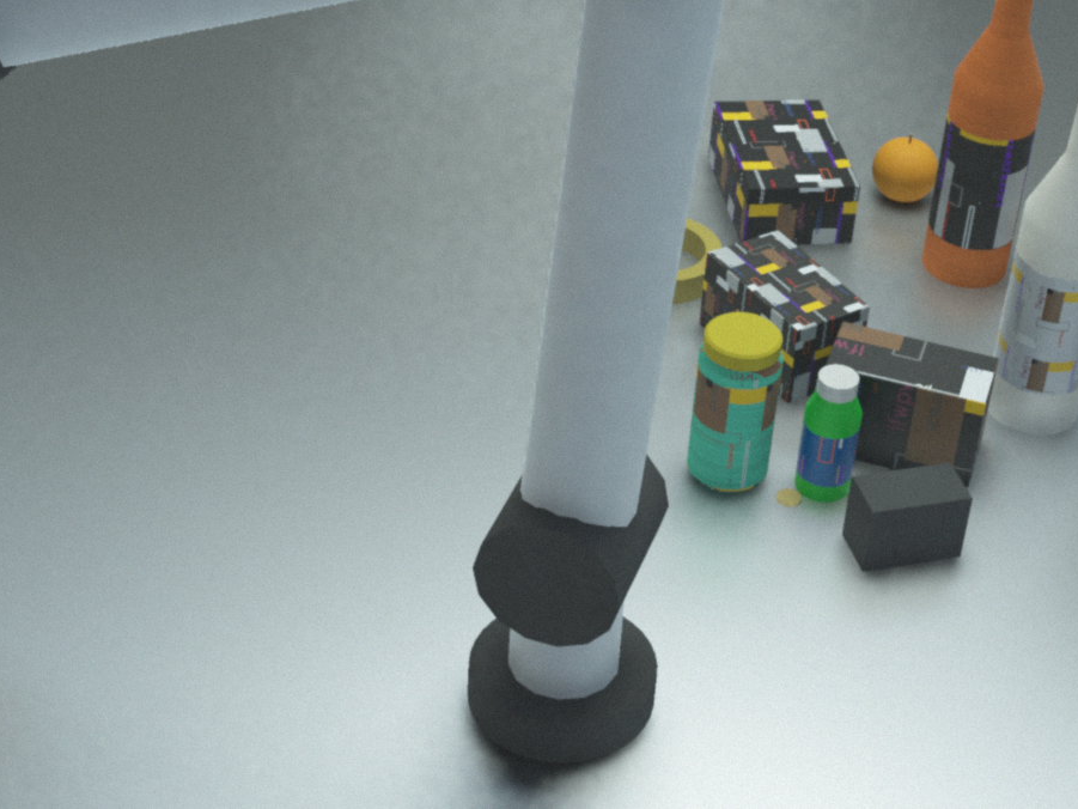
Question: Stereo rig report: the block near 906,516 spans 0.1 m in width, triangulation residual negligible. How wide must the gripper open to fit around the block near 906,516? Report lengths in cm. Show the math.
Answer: Real span = 10.0 cm (your figure)
No estimate is needed, so the answer is 10.0 cm.
